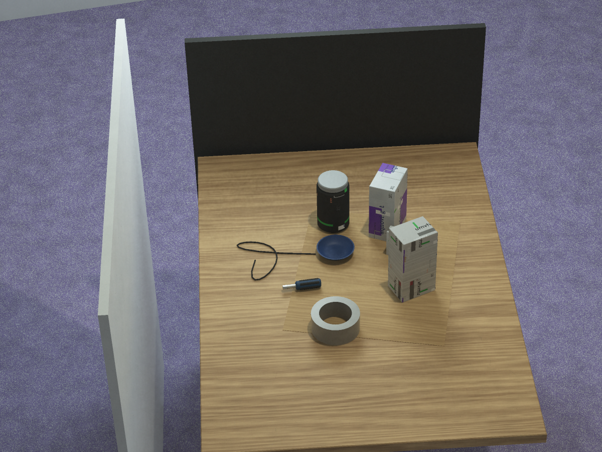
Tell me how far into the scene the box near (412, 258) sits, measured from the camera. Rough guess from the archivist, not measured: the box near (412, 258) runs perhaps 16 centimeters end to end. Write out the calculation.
Actual size: about 19.8 cm
Edges: (411, 299), (413, 219)
Size in the image = sqrt((413 - 411)^2 + (299 - 219)^2) = 80 px
Focal length: about 1520 px
Depth = focal length * actual size / size in the image = 1520 * 19.8 / 80 = 376.2 cm
